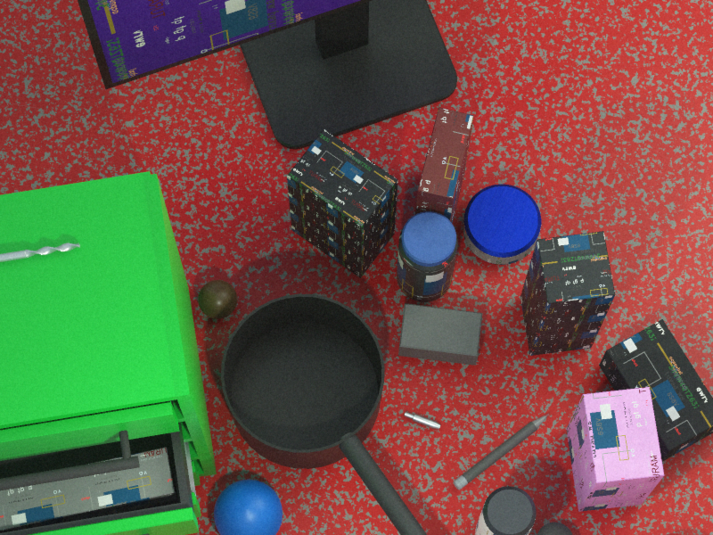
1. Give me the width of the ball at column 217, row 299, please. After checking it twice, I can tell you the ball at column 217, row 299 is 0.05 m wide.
0.05 m wide.
